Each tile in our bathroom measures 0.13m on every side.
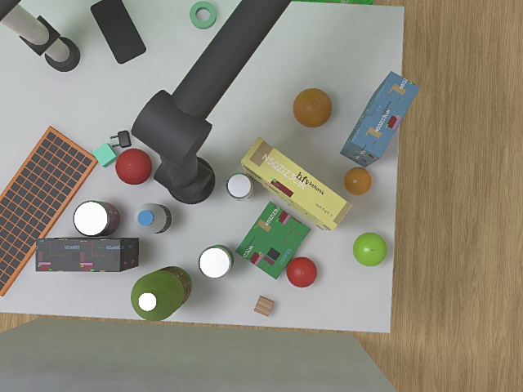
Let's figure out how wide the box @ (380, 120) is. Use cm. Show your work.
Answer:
Distance from the camera: about 131.9 cm
Endpoints: (364, 111), (396, 129)
Span in pixels = sqrt((396 - 364)^2 + (129 - 111)^2) = 37 px
Focal length: about 710 px
Real span = distance from the camera * span in pixels / focal length = 131.9 * 37 / 710 = 6.9 cm
